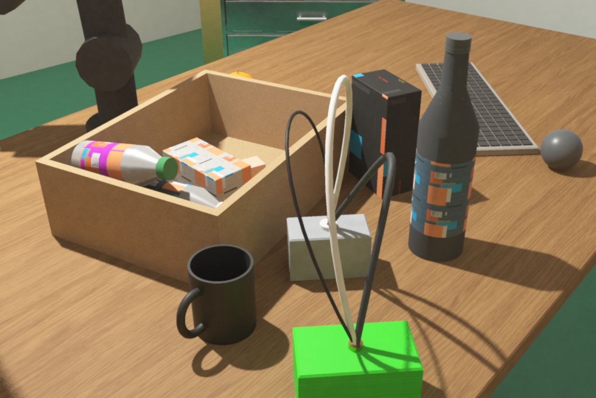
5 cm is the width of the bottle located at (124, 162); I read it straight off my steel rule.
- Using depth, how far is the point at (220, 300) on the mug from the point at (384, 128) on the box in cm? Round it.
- 41 cm
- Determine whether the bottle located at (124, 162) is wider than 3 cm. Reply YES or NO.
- YES
